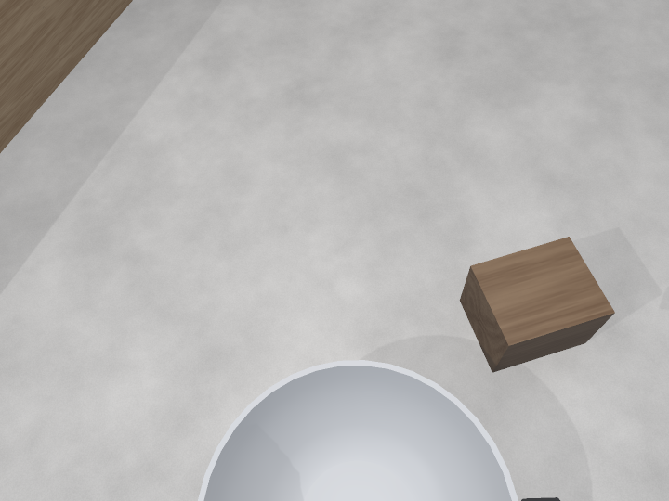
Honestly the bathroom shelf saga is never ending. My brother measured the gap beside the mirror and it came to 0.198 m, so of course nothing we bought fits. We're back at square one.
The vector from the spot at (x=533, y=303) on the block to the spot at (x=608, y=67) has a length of 0.261 m.
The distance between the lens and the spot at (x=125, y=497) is 0.314 m.
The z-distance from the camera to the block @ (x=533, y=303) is 0.303 m.
